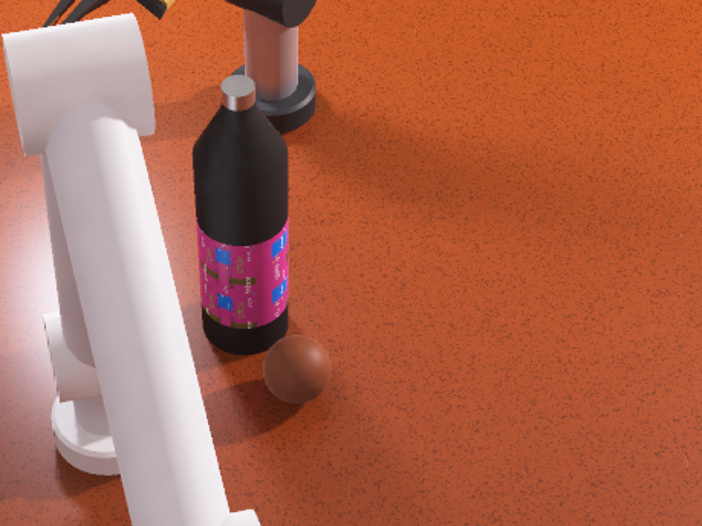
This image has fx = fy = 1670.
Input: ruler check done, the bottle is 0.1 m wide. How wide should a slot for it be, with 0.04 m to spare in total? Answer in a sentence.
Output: Going by the figure you gave, it's 0.14 m.
